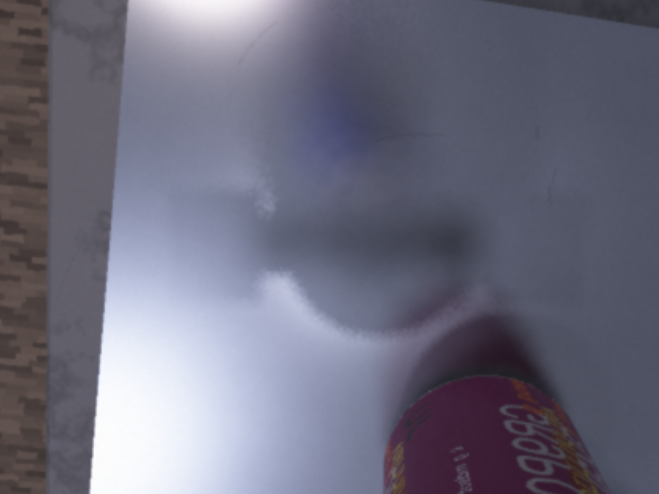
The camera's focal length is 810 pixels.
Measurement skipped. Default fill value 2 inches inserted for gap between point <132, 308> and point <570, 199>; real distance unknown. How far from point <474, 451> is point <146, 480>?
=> About 4.9 inches.
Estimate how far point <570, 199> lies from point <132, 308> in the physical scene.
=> About 5.6 inches.
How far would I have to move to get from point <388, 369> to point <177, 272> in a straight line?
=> About 2.9 inches.
